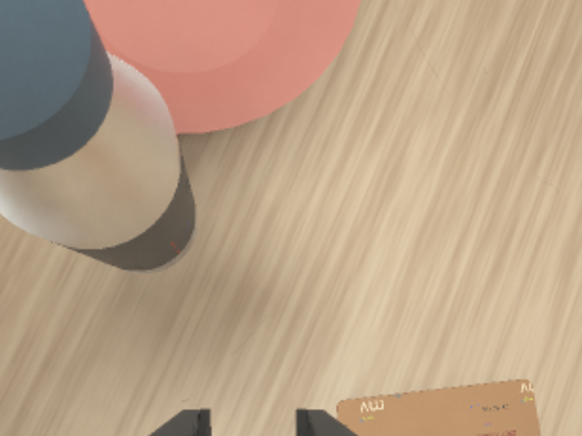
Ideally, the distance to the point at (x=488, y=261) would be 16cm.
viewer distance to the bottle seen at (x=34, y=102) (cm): 6.2
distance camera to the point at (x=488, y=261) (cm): 21.2
